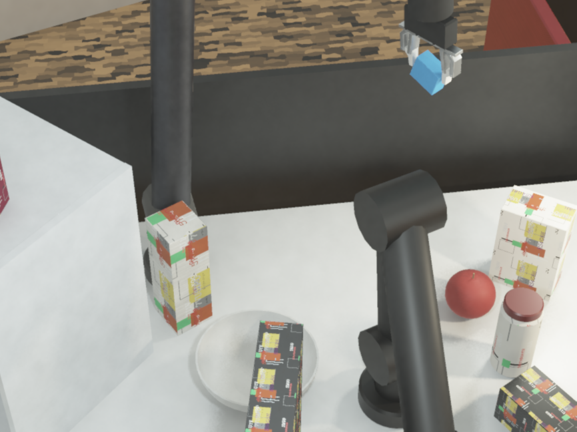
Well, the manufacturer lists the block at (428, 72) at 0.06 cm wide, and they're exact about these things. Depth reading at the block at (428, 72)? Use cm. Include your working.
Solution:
0.06 cm can't be right, so I'll go by the picture.
Actual size ~ 5.7 cm
Edge pixels: (416, 59), (443, 85)
Apparent size = sqrt((443 - 416)**2 + (85 - 59)**2) = 37 px
Focal length ~ 1090 px
Depth = focal length * actual size / apparent size = 1090 * 5.7 / 37 = 167.9 cm
